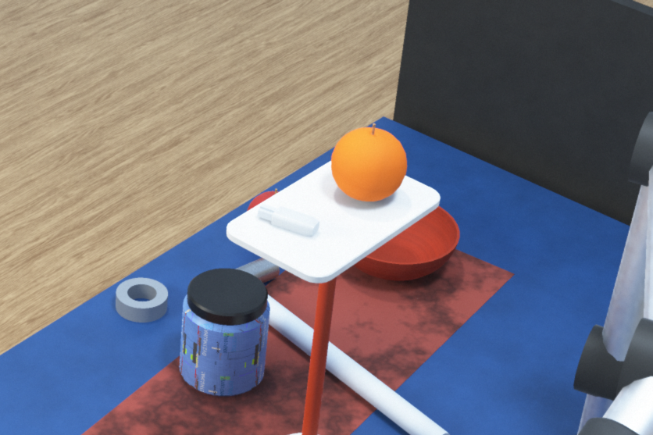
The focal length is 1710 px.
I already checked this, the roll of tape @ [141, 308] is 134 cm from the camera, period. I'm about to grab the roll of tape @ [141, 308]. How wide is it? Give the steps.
Distance ≈ 134.0 cm (your figure)
Edge pixels: (115, 300), (167, 300)
Apparent size = 167 - 115 = 52 px
Actual size = distance · apparent size / focal length = 134.0 · 52 / 1710 = 4.1 cm
